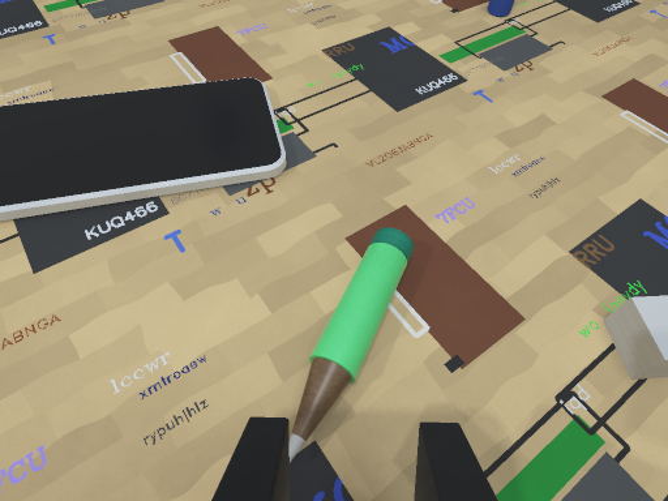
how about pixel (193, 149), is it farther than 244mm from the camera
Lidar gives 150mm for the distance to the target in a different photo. Nope.
